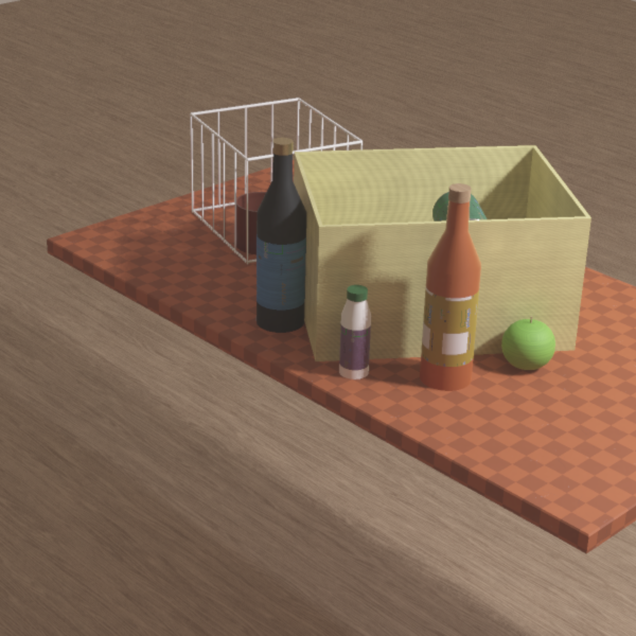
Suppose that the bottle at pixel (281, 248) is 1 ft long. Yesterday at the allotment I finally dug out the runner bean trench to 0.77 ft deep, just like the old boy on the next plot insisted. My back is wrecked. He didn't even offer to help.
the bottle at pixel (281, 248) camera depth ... 6.9 ft
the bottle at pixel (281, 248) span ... 1 ft
